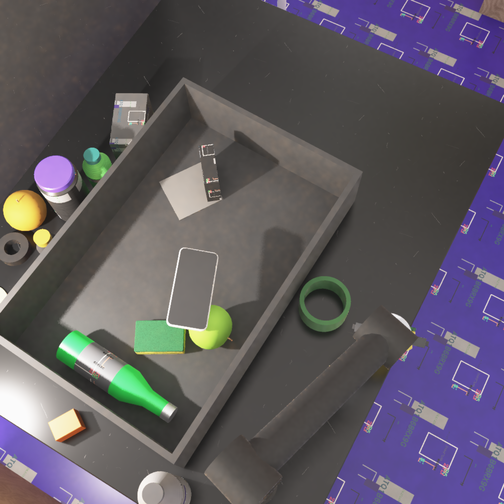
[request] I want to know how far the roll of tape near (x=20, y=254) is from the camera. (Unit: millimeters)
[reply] 1215
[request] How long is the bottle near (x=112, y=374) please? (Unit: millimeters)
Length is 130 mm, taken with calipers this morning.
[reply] 130
